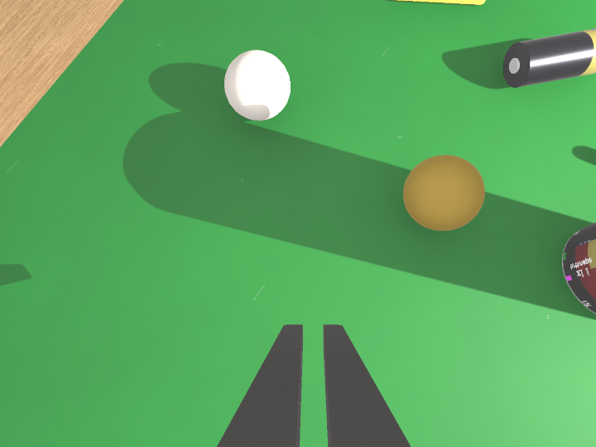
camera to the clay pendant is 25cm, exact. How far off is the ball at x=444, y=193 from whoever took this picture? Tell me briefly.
16.9cm.
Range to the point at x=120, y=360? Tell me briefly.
Maybe 18.8cm.
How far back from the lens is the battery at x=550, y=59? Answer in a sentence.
That's 20.7cm.
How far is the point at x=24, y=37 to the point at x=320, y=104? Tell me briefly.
approx 178.6cm
